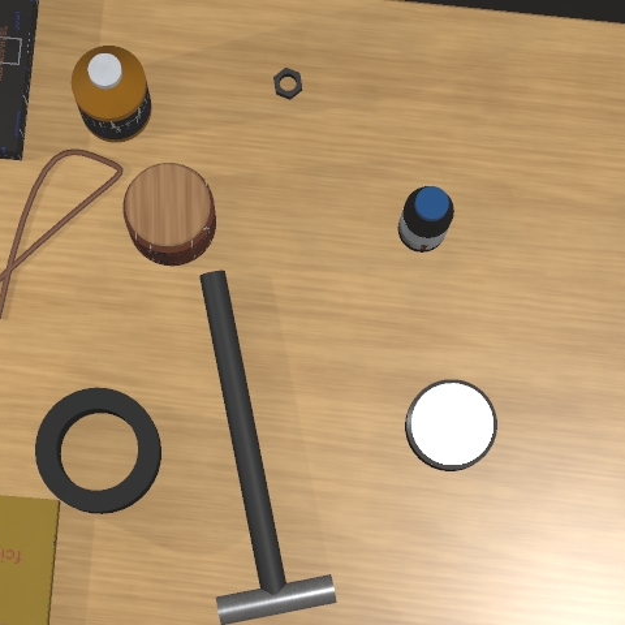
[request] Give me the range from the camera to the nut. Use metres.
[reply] Around 2.24 m
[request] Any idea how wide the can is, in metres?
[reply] Around 0.09 m
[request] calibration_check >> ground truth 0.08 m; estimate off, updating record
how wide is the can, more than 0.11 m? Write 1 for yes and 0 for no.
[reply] 0
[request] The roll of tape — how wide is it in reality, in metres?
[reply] Around 0.11 m
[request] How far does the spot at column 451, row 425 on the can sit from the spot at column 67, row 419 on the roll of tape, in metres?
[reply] Around 0.34 m
